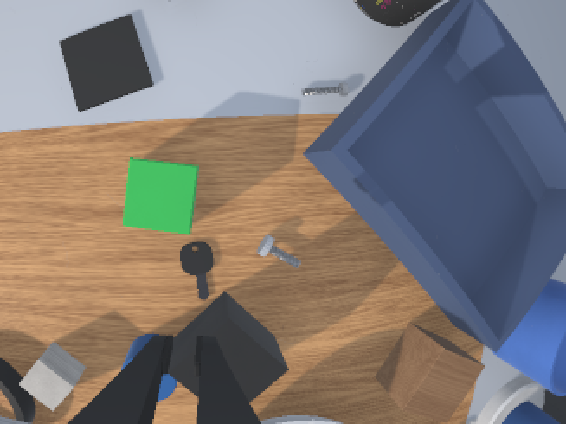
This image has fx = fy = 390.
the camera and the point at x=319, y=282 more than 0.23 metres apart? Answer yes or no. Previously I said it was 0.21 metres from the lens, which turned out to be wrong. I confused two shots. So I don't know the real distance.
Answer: yes
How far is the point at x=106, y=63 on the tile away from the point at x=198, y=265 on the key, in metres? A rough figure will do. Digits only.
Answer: 0.15
